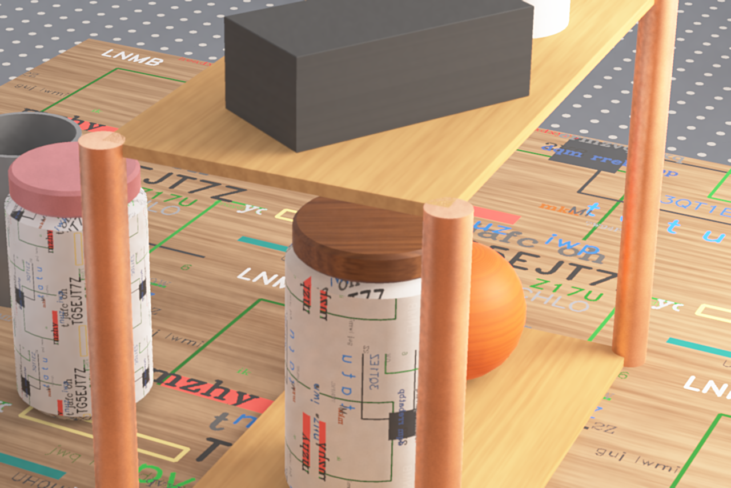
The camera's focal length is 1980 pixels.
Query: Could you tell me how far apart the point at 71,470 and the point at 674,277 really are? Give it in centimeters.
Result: 41.3
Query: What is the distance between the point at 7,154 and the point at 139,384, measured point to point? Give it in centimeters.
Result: 21
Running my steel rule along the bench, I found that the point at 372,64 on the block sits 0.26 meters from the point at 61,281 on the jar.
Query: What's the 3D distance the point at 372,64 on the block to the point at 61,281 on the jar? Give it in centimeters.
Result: 26
